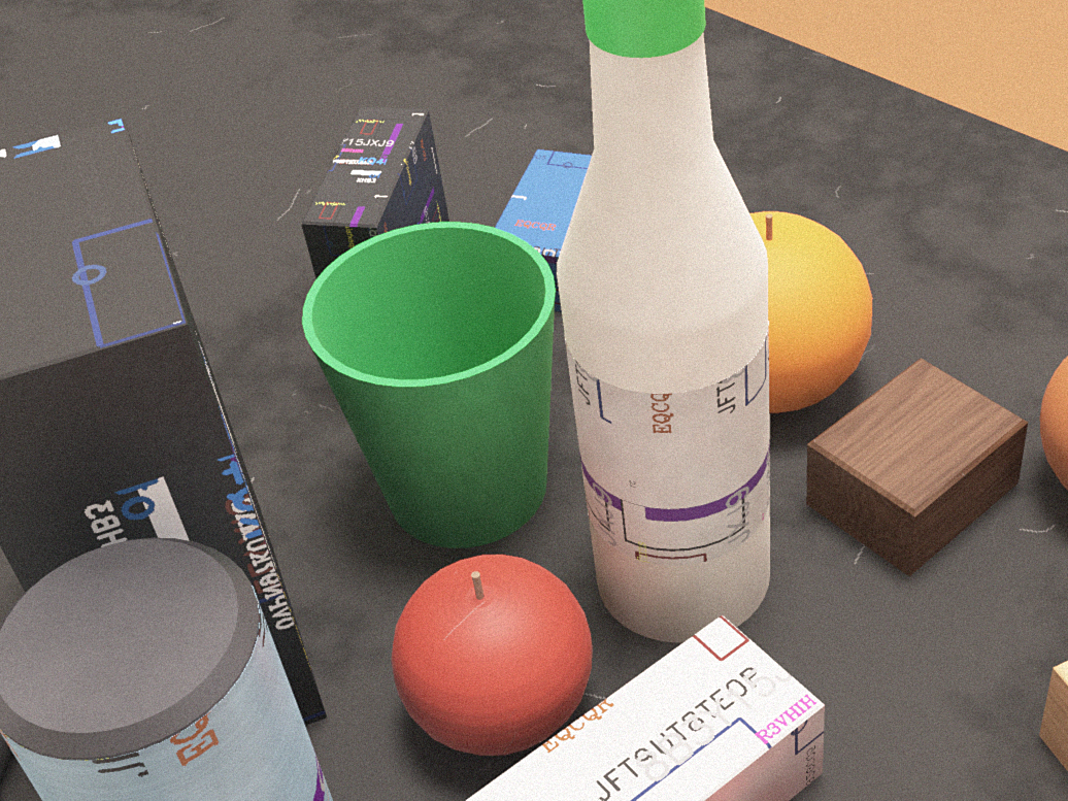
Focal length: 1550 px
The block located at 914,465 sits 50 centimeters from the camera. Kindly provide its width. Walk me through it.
Depth ≈ 50.0 cm (from the question)
Endpoints: (839, 527), (988, 398)
Size in the image = √((988 - 839)² + (527 - 398)²) = 197 px
Physical size = depth · size in the image / focal length = 50.0 · 197 / 1550 = 6.4 cm
